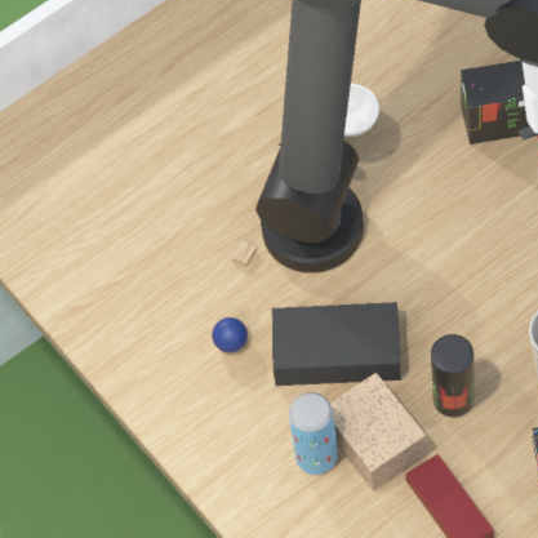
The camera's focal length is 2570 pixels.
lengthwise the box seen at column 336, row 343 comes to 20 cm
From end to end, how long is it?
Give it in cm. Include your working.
True size ≈ 20.0 cm (from the question)
There's nothing to calculate: the length is 20.0 cm.
